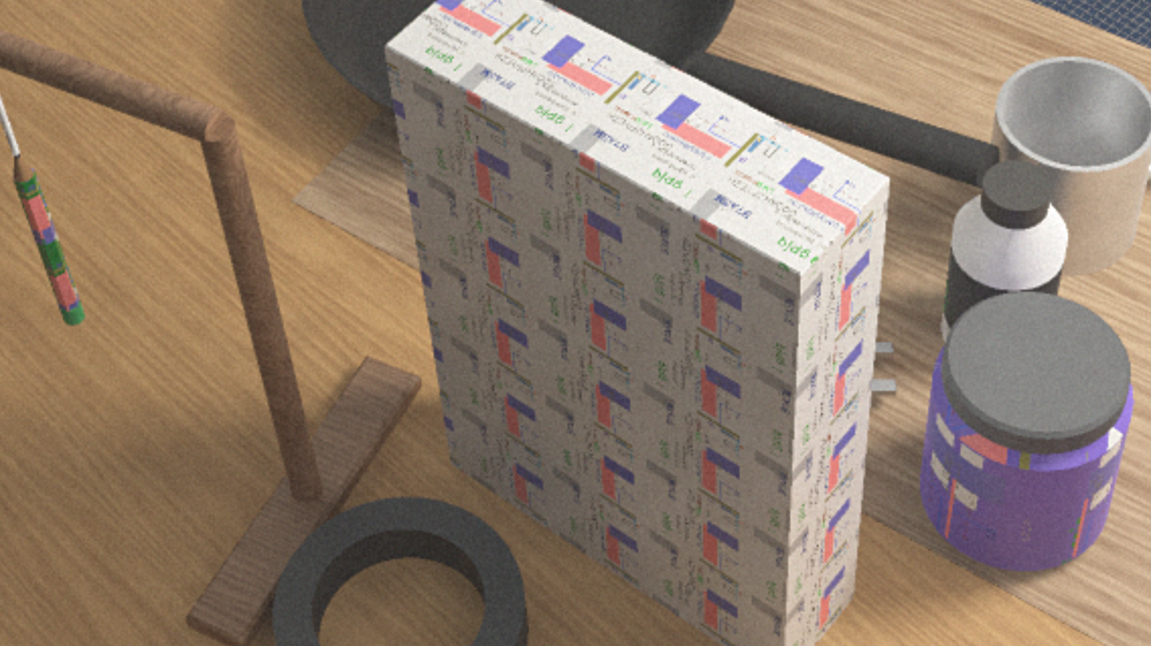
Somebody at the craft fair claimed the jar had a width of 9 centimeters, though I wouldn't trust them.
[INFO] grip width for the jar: 7.9 centimeters
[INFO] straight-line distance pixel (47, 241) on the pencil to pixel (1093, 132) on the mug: 51.7 centimeters
